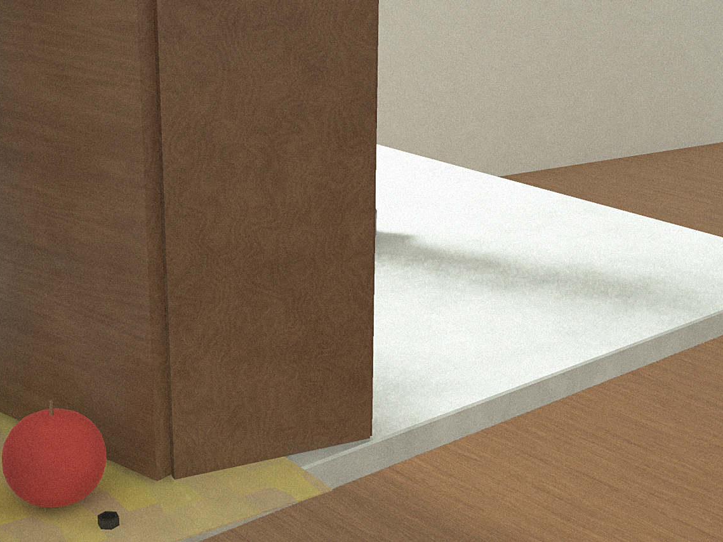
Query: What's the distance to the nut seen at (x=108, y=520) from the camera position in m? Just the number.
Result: 0.883
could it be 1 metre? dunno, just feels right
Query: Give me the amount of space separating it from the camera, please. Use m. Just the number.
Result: 0.883
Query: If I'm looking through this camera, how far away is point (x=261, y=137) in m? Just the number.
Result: 0.906
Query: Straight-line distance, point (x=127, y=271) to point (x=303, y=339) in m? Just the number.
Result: 0.14
